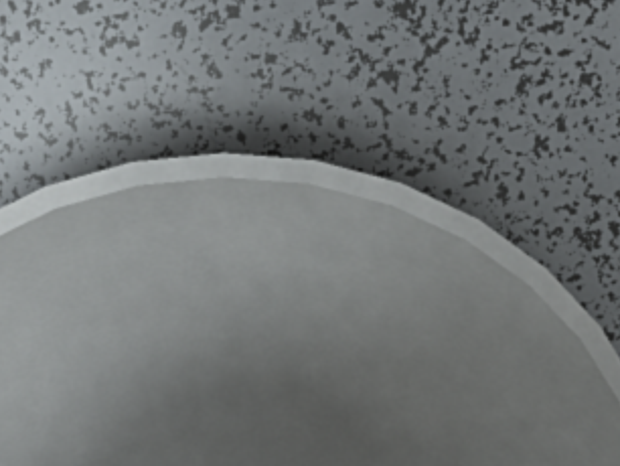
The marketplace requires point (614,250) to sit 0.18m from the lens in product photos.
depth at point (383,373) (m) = 0.14
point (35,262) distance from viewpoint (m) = 0.12
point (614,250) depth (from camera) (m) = 0.15
